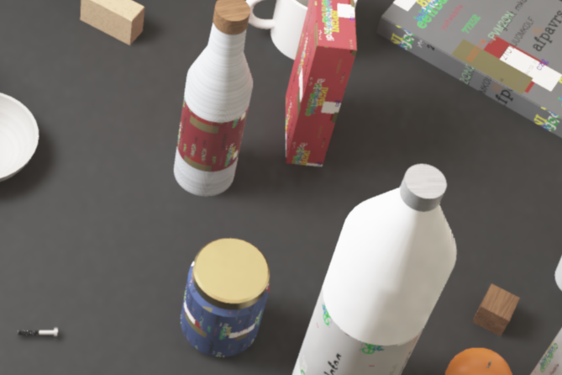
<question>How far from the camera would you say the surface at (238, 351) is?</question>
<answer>109 centimeters</answer>
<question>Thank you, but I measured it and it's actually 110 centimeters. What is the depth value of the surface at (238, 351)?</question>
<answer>110 centimeters</answer>
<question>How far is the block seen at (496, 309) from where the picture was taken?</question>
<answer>115 centimeters</answer>
